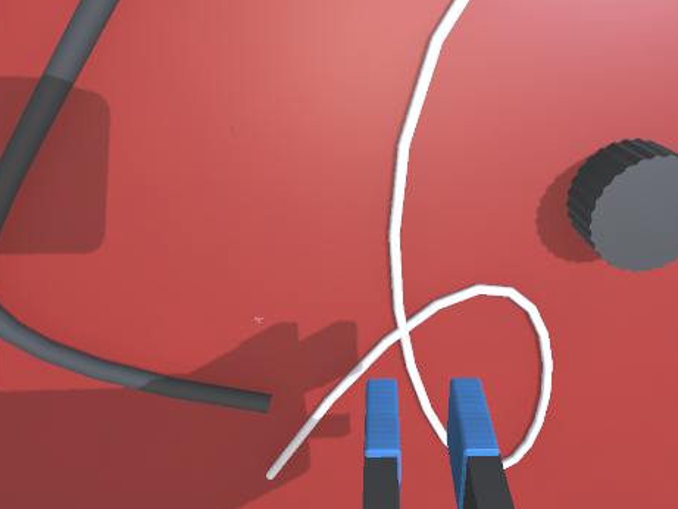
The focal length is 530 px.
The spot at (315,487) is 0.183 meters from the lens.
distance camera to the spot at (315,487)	0.183 meters
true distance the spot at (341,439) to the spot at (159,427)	0.058 meters
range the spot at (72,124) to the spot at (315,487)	0.134 meters
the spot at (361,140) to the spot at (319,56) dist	0.021 meters
